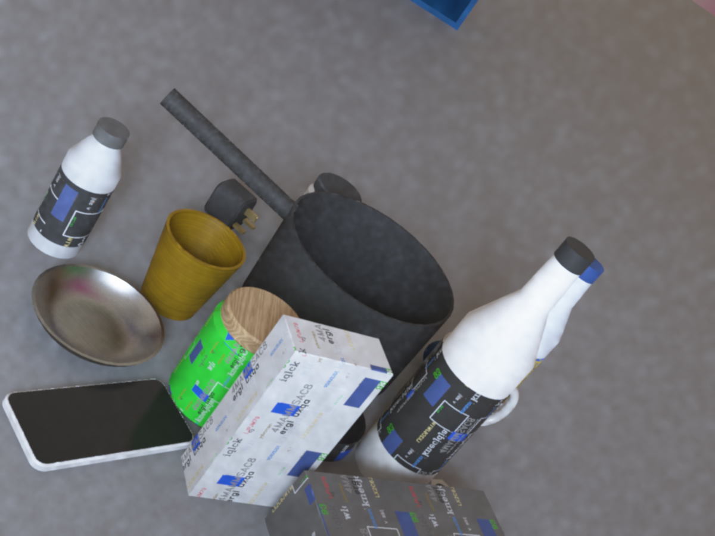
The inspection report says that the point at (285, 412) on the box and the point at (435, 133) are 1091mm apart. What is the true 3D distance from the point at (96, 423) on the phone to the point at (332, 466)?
248mm.
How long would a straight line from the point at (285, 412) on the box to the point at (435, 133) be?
1091mm.
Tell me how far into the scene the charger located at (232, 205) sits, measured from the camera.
1185mm.
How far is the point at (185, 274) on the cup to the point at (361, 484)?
267mm.
